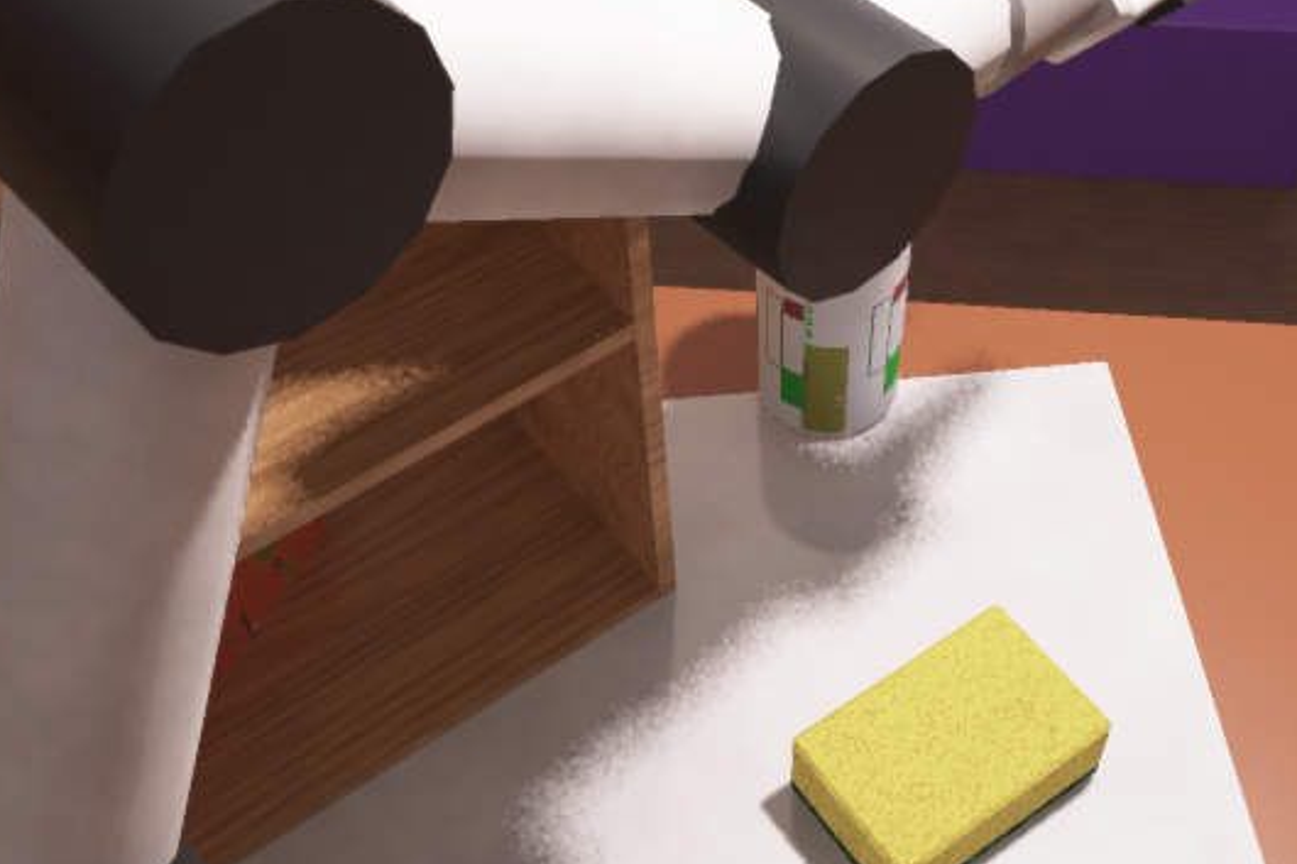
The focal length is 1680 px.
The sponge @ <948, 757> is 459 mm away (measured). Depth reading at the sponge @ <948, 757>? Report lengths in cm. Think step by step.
Distance from the camera ≈ 45.9 cm (given)
There's nothing to calculate: the depth is 45.9 cm.
